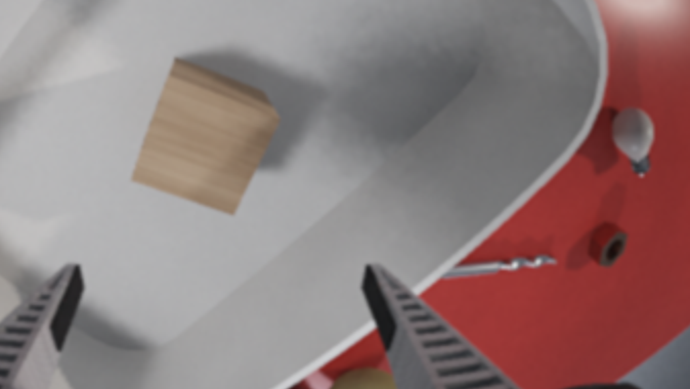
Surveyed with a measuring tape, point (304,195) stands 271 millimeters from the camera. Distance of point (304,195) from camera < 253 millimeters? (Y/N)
N.
